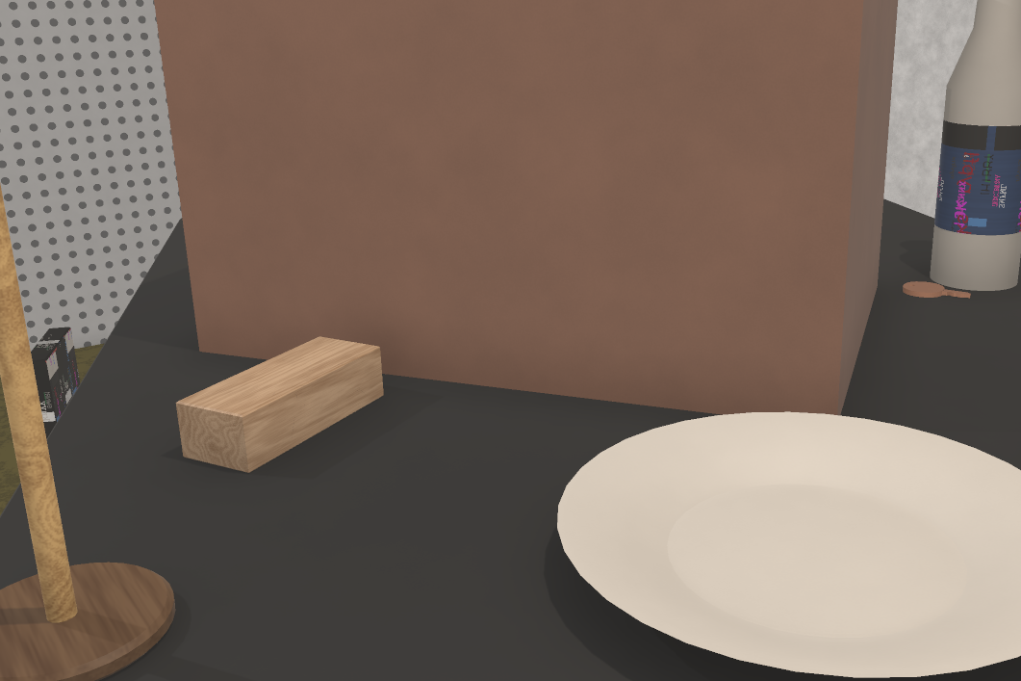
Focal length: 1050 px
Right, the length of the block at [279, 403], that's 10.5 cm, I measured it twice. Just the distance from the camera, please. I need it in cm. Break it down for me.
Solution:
Real size = 10.5 cm (as stated)
Opposite edges: (183, 450), (380, 360)
Size in pixels = sqrt((380 - 183)^2 + (450 - 360)^2) = 217 px
Distance from the camera = focal length * real size / size in pixels = 1050 * 10.5 / 217 = 50.8 cm
